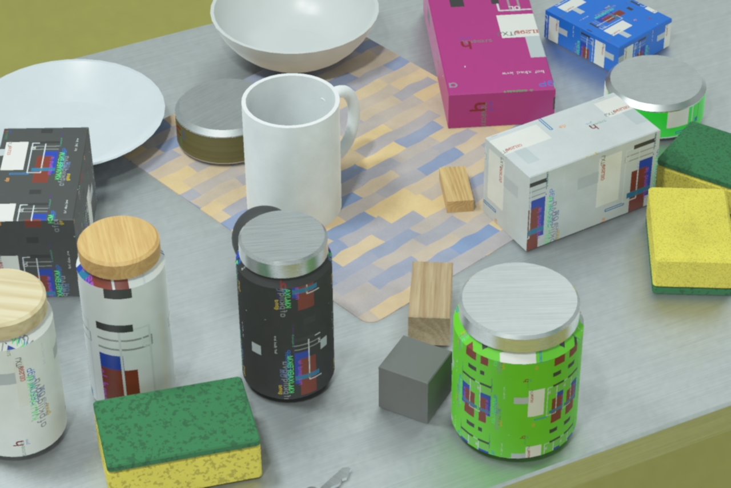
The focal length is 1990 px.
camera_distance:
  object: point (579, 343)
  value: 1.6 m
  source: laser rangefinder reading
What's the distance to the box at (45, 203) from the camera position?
Roughly 1.78 m
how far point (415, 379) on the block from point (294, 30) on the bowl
Roughly 0.63 m
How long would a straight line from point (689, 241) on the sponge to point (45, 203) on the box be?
Roughly 0.58 m
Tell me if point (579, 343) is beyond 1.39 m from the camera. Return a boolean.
True
